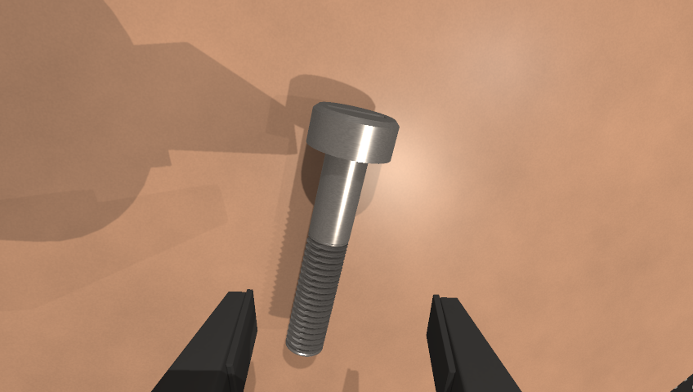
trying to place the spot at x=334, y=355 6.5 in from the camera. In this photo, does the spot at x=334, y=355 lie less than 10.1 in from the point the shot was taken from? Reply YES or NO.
YES
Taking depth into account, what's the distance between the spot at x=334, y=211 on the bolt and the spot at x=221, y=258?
I get 2.2 in.
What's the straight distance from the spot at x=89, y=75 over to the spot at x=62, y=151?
approx 1.1 in
